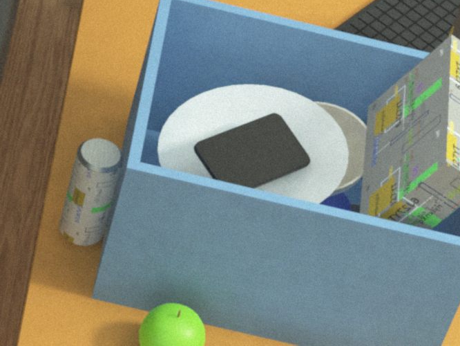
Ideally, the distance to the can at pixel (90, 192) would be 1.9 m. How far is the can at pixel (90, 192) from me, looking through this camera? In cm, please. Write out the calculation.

Physical size ≈ 5.2 cm
Edge pixels: (69, 186), (113, 197)
Size in the image = √((113 - 69)² + (197 - 186)²) = 45 px
Focal length ≈ 2300 px
Distance from the camera = focal length × physical size / size in the image = 2300 × 5.2 / 45 = 265.8 cm
